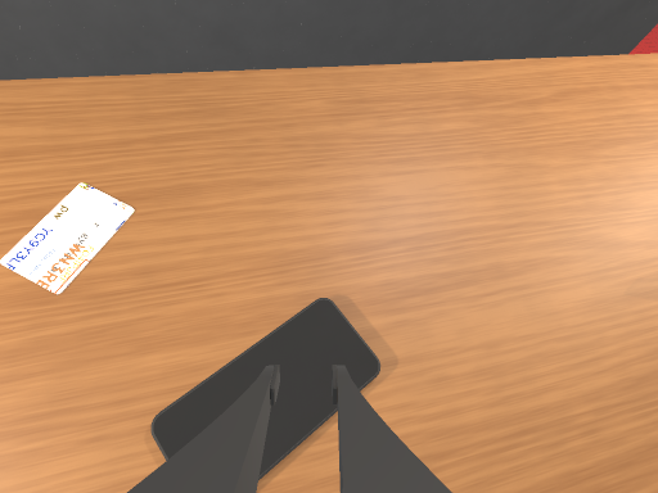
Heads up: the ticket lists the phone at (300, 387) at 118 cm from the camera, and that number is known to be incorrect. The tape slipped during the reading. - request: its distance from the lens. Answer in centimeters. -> 26.6 cm
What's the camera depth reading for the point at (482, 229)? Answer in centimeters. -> 35.8 cm
